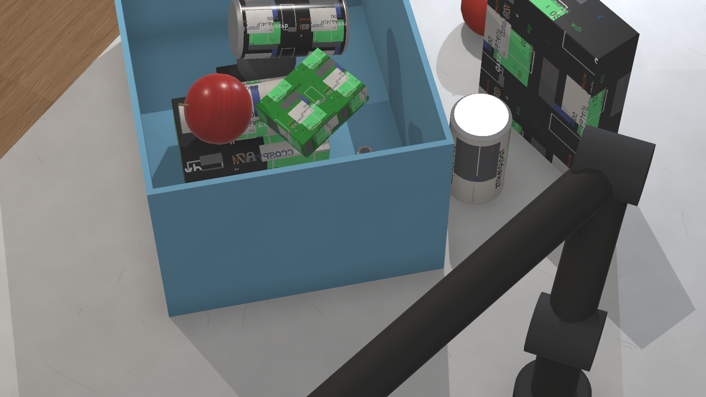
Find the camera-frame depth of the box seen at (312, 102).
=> 1.62 meters from the camera.
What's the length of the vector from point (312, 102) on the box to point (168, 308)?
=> They're about 0.26 meters apart.
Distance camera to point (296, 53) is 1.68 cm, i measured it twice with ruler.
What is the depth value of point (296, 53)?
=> 1.68 cm can't be right. It looks like about 1.68 meters.
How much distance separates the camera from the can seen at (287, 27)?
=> About 1.66 meters.
